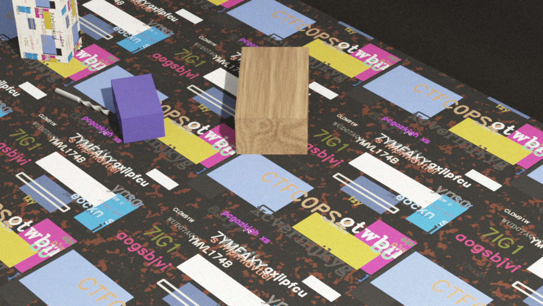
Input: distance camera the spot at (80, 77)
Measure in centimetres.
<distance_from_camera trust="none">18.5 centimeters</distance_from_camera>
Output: 121.2 centimeters
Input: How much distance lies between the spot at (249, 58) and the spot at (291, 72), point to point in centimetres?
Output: 4.5 centimeters
